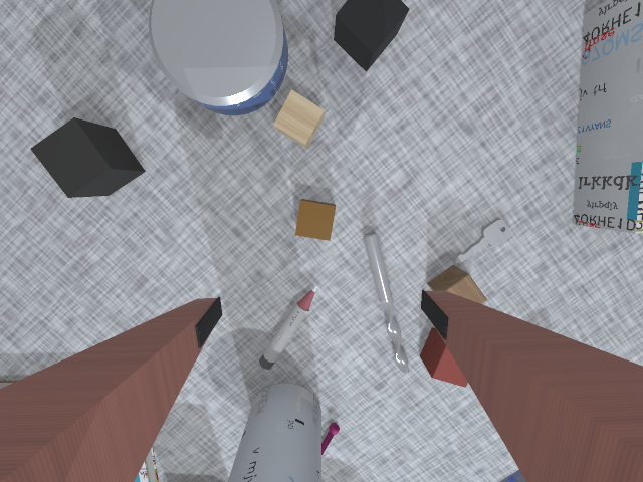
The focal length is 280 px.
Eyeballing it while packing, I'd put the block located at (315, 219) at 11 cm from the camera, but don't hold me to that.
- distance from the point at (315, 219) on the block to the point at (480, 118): 15 cm
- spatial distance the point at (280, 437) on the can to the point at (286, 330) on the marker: 7 cm
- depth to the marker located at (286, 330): 24 cm
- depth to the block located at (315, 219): 21 cm
